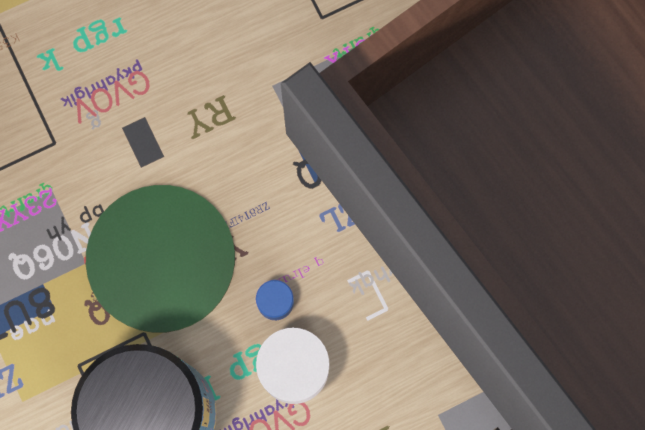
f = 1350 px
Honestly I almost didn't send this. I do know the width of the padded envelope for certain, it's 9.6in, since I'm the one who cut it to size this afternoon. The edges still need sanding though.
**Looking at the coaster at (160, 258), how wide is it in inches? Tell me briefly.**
Something like 3.8in.

